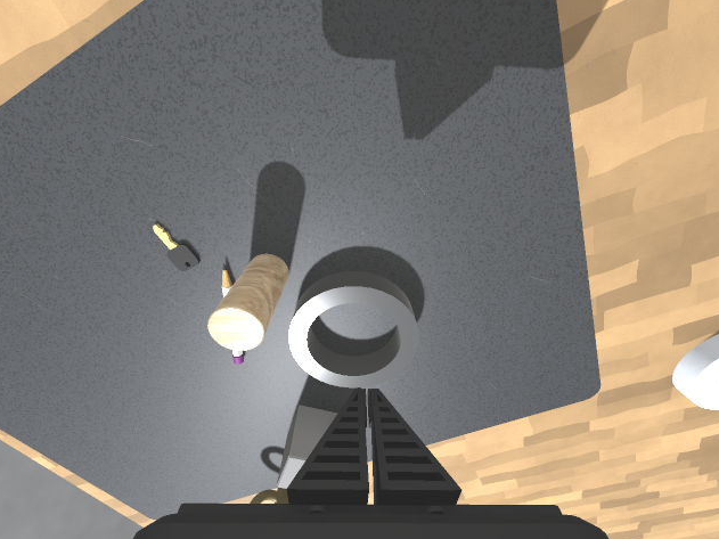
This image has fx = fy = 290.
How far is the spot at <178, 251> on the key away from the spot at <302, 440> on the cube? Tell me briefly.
20 cm

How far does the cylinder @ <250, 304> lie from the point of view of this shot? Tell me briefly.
The camera is 16.3 cm from the cylinder @ <250, 304>.

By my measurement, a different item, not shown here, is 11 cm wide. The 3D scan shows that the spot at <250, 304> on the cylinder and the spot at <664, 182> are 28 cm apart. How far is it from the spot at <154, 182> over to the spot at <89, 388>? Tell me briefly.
22.9 cm

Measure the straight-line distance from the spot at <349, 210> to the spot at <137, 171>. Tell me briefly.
It comes to 14 cm.

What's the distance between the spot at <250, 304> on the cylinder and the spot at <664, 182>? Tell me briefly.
28 cm, going by the figure you gave.

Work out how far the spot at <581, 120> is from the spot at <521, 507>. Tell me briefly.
I get 20.6 cm.

